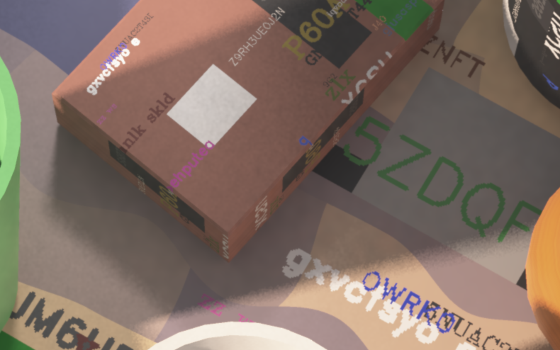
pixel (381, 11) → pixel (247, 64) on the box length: 4 centimetres
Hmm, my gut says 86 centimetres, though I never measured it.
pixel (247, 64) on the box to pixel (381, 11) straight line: 4 centimetres
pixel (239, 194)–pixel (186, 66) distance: 4 centimetres
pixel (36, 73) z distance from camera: 68 centimetres
